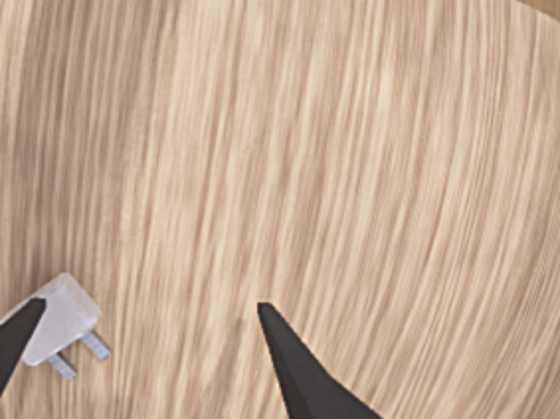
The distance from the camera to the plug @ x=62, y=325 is 6.5 inches.
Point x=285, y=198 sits 7.6 inches from the camera.
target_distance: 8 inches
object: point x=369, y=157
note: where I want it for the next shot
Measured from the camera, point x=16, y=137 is 6.3 inches away.
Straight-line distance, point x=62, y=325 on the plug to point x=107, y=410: 2.6 inches.
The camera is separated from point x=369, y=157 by 7.7 inches.
